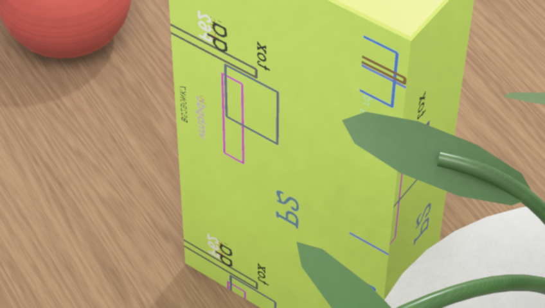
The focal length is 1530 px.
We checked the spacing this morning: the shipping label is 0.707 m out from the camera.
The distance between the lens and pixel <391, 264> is 0.524 m.
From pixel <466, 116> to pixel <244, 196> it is 0.15 m.
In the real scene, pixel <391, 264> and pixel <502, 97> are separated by 0.168 m, point to point.
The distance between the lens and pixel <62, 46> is 0.656 m.
